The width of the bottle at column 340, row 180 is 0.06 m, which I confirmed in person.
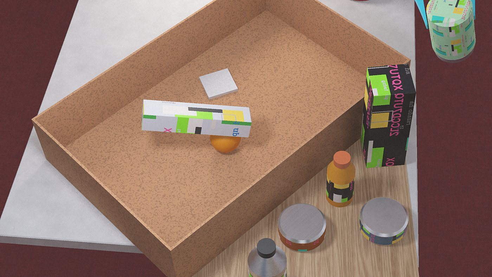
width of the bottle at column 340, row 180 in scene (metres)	0.06
